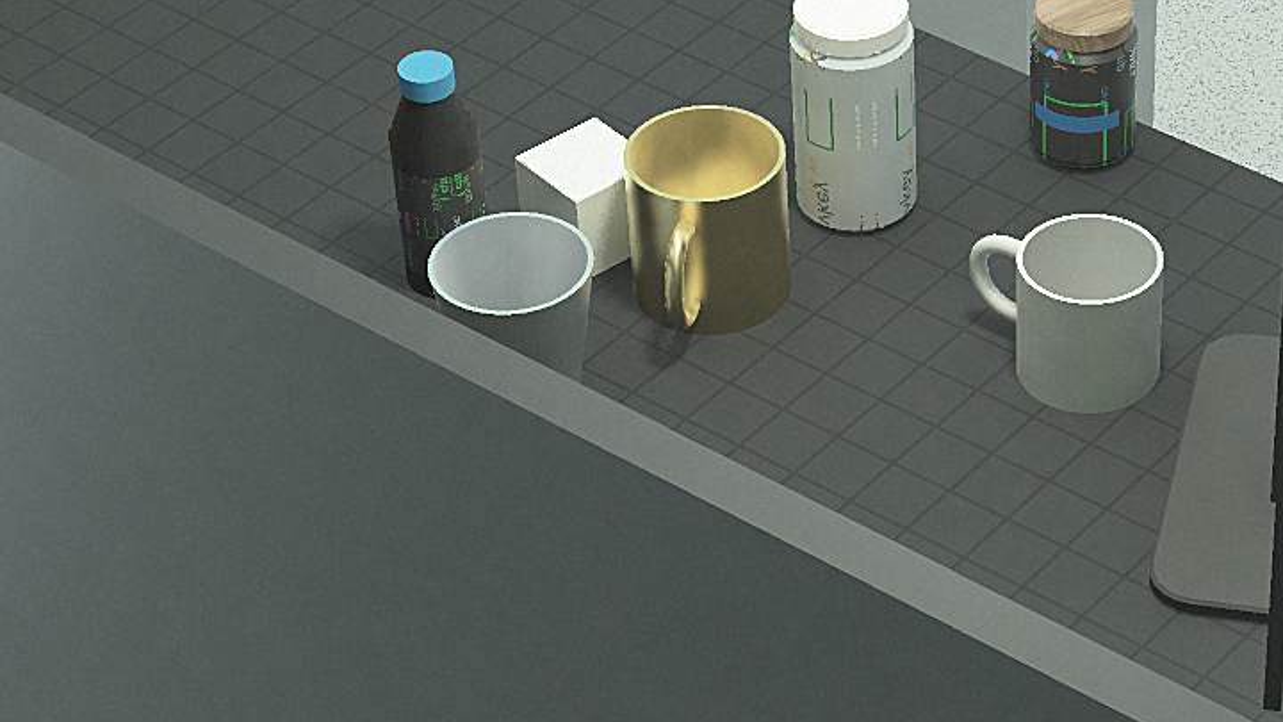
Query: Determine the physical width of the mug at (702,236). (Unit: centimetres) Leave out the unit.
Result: 9
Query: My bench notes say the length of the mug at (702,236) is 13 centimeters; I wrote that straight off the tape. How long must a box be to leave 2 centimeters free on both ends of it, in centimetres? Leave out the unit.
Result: 17
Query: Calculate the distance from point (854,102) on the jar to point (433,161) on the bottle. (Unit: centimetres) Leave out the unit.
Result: 24
